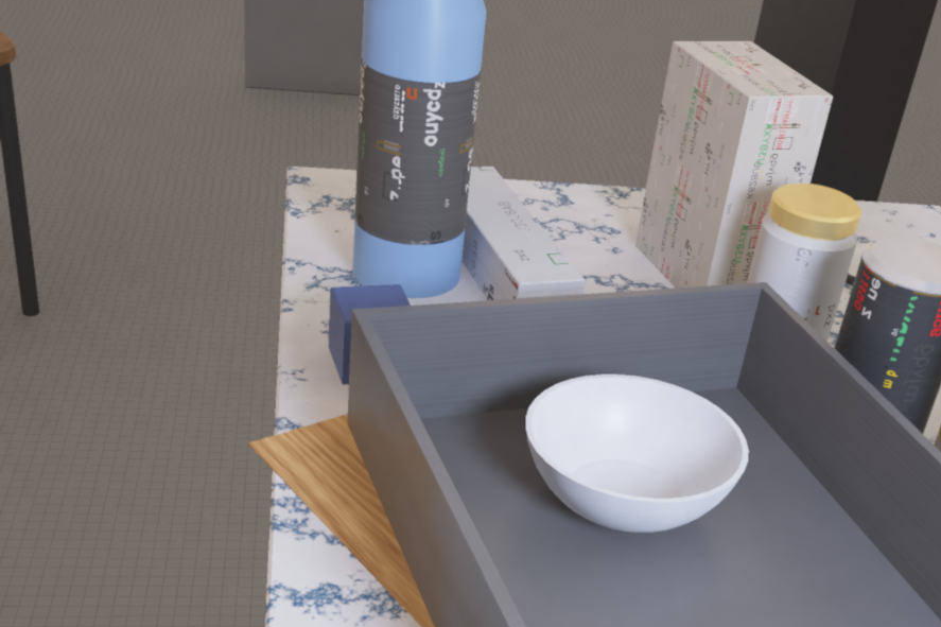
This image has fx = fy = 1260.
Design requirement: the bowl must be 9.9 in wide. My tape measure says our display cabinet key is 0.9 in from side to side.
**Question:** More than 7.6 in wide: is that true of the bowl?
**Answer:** No.

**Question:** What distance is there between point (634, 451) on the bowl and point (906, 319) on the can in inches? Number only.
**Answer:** 6.6

